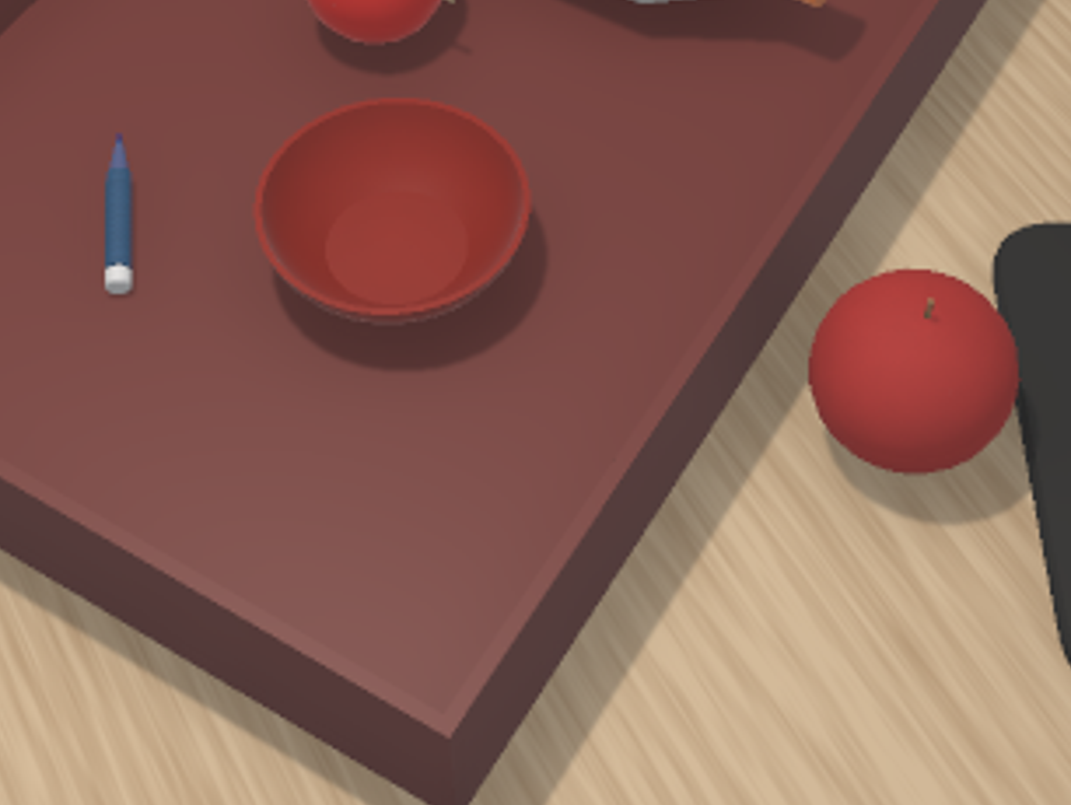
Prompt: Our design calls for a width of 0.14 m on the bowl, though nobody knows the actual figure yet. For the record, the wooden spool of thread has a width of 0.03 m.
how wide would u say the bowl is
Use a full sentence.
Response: In reality, the bowl is 0.12 m wide.

